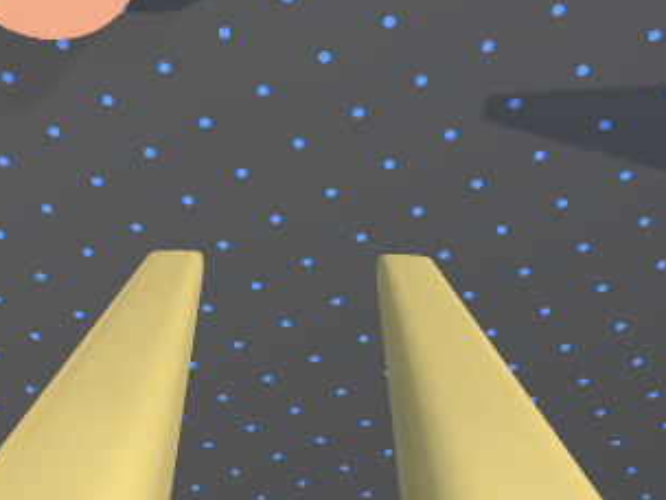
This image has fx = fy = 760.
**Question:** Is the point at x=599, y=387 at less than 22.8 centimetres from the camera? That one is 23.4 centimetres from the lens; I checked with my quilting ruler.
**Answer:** no

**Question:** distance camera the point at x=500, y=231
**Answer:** ~19.7 centimetres

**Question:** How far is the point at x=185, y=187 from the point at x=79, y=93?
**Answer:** ~3.4 centimetres

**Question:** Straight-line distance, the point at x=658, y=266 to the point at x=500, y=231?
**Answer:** ~4.5 centimetres

